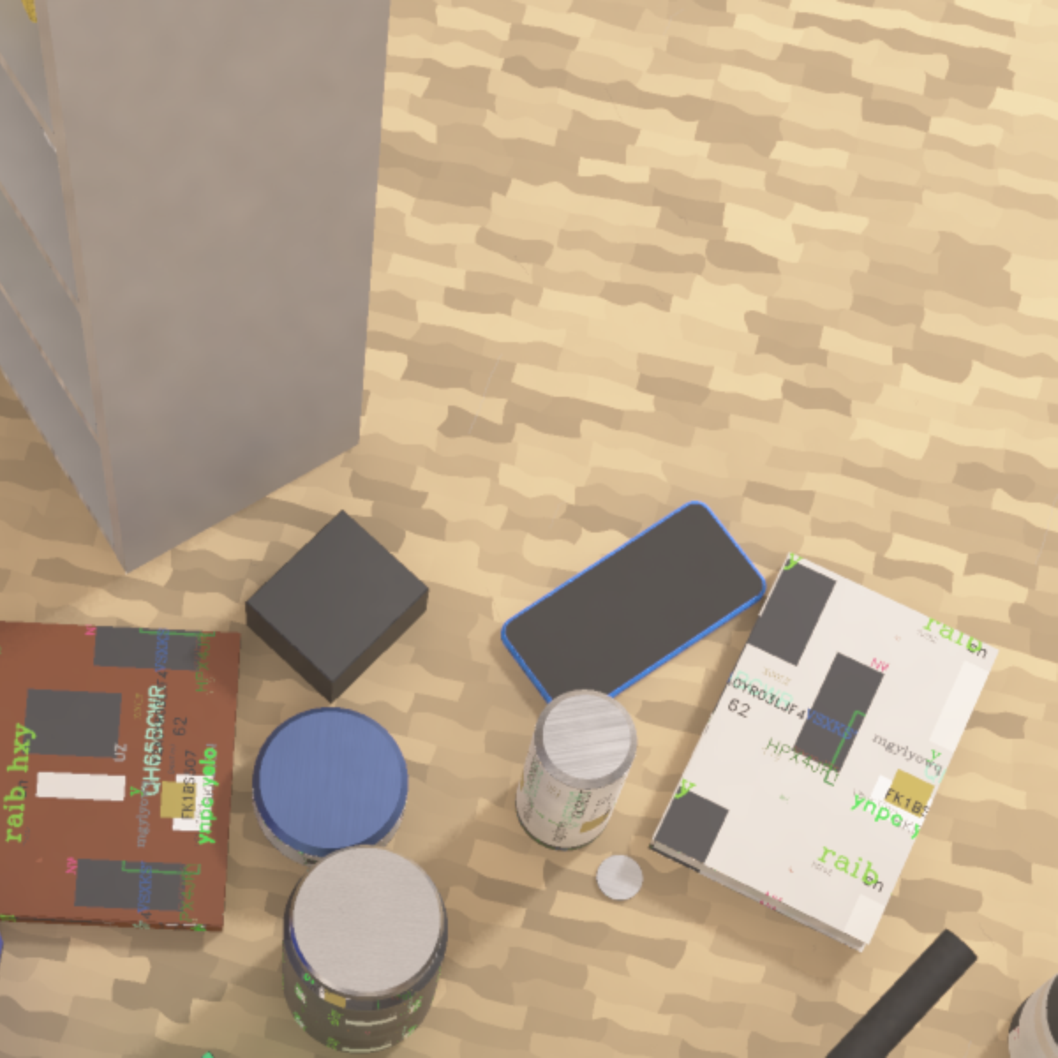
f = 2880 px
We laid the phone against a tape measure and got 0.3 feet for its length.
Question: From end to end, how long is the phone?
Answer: 0.3 feet.

